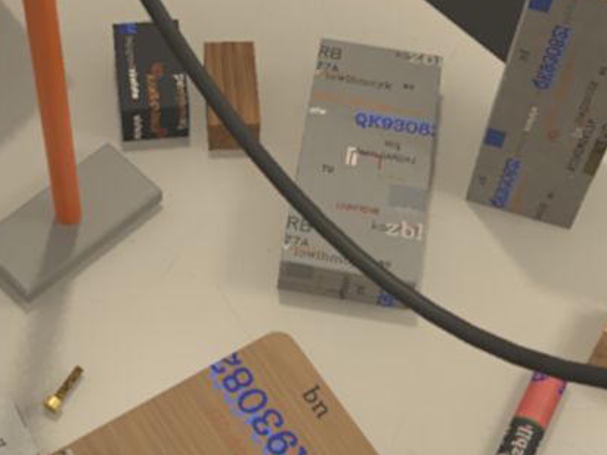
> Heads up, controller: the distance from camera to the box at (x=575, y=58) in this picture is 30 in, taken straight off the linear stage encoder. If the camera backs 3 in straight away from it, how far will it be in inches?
33 in
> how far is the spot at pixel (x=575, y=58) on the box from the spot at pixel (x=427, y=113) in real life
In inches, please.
roughly 6 in
